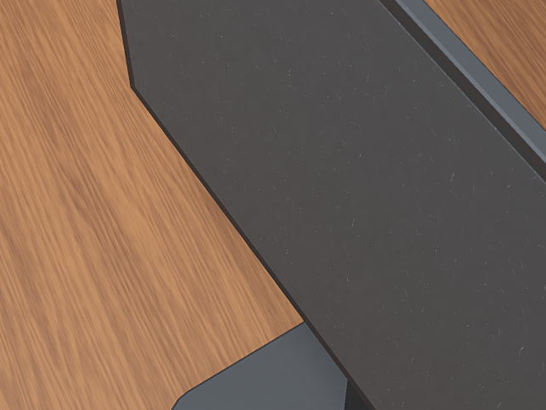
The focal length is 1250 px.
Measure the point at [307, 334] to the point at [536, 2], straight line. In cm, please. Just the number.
35.4

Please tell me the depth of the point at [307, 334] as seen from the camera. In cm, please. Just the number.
83.6

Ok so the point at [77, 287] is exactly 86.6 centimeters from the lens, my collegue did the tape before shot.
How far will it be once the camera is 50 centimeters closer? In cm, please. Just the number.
36.6

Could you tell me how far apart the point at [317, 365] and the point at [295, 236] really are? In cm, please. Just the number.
20.7

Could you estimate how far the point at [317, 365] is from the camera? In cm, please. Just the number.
82.3

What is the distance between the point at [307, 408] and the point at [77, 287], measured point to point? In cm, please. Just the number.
18.4

